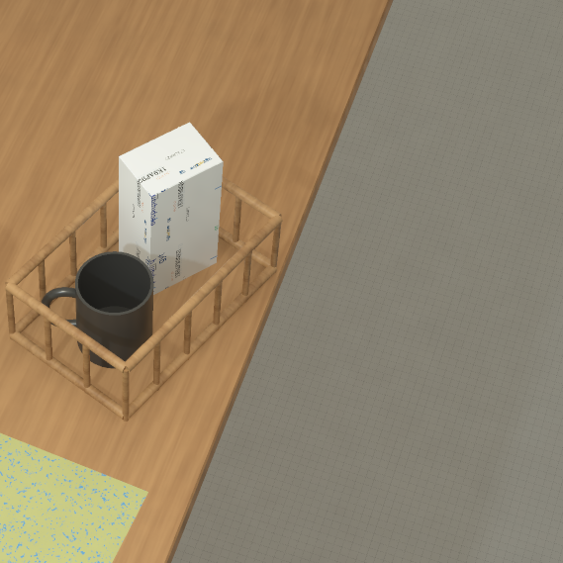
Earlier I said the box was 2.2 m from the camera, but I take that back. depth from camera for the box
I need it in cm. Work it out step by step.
Physical span ≈ 10.4 cm
Edge pixels: (119, 208), (219, 208)
Span in pixels = 219 - 119 = 100 px
Focal length ≈ 1980 px
Depth = focal length * physical span / span in pixels = 1980 * 10.4 / 100 = 205.9 cm
